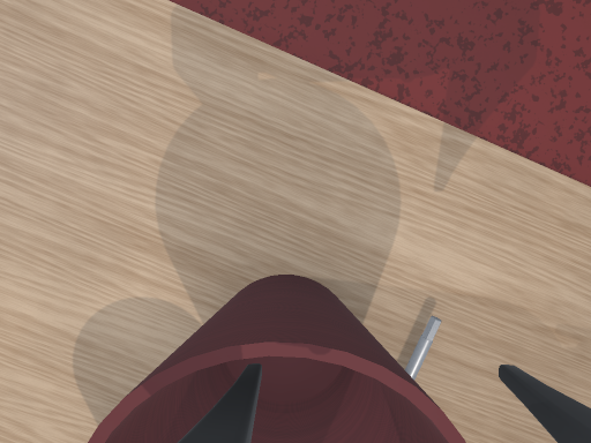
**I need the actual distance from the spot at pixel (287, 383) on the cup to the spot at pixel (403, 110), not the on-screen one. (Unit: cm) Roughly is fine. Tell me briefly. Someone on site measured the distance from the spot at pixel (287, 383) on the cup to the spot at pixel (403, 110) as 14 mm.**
About 14 centimetres, going by the photo. Is 14 mm a typo?

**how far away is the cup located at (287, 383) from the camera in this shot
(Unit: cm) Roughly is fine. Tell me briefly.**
Around 18 centimetres.

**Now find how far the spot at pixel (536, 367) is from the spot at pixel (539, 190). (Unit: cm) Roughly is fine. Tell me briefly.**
Roughly 9 centimetres in a straight line.

